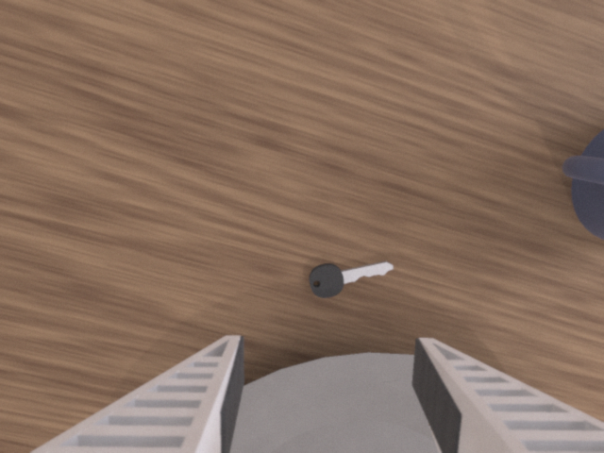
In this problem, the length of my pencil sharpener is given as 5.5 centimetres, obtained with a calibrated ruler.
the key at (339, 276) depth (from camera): 24.2 centimetres
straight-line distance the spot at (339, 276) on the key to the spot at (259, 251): 4.5 centimetres
